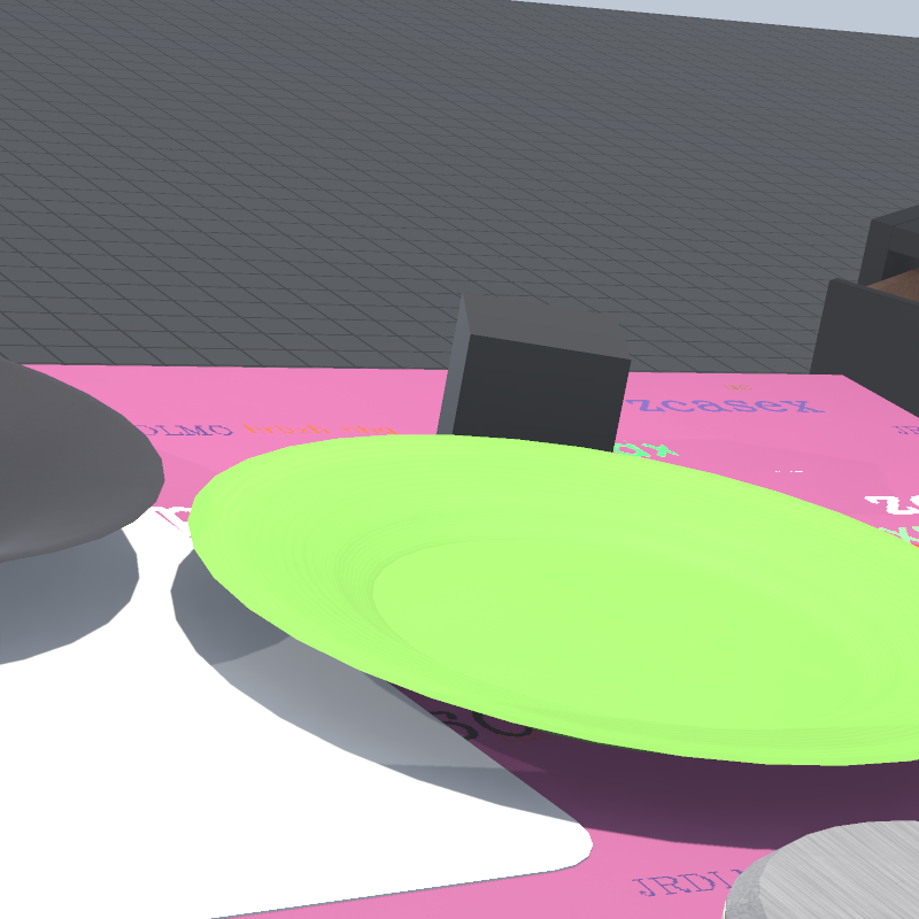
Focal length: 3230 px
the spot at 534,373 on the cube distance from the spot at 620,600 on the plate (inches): 3
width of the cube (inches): 1.6
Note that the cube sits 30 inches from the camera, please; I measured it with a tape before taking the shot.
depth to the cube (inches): 30
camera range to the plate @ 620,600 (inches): 27.7
